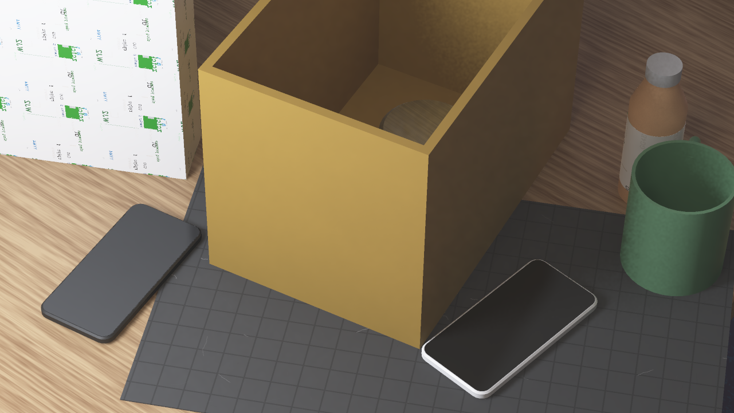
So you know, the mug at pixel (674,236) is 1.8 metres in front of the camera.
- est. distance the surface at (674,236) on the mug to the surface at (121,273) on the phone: 0.48 metres
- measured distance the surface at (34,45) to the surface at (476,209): 0.41 metres
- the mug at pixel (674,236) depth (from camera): 1.8 metres
